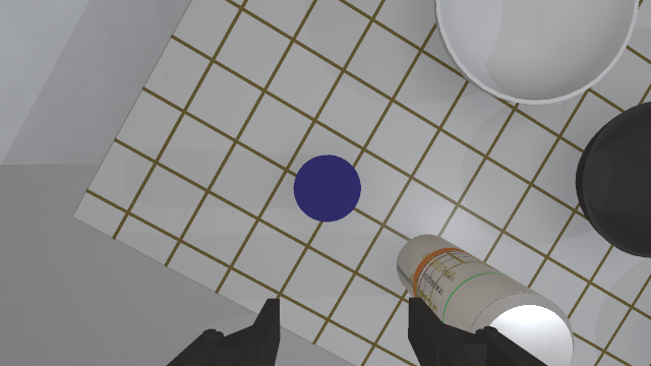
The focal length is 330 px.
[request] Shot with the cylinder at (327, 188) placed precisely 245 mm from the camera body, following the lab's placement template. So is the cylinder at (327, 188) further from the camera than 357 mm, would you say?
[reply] No
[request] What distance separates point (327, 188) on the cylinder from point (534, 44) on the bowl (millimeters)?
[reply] 241 mm
